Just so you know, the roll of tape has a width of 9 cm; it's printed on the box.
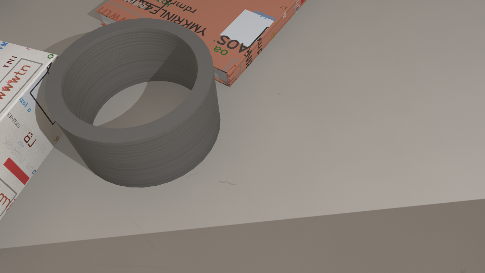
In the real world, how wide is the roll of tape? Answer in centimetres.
9 cm
